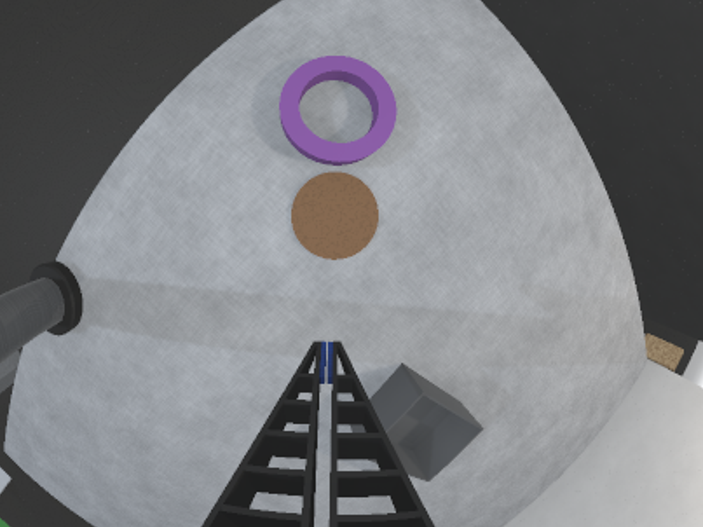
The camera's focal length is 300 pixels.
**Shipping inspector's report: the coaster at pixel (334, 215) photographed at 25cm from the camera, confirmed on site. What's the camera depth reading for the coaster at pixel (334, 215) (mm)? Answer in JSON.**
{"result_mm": 250}

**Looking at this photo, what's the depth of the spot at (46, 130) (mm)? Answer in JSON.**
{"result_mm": 542}

